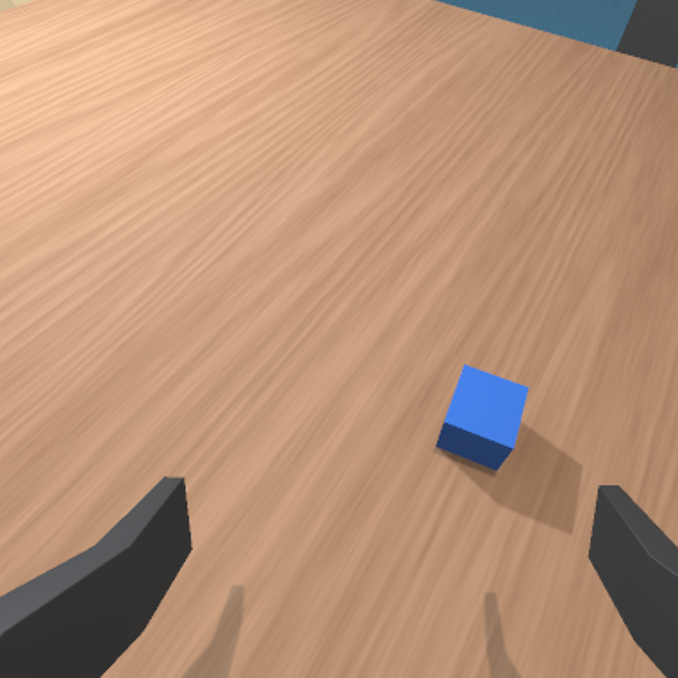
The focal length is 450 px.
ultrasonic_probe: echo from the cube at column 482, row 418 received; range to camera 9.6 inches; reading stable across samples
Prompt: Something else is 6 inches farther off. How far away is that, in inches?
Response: 15.6 inches

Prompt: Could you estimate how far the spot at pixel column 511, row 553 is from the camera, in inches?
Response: 9.5 inches

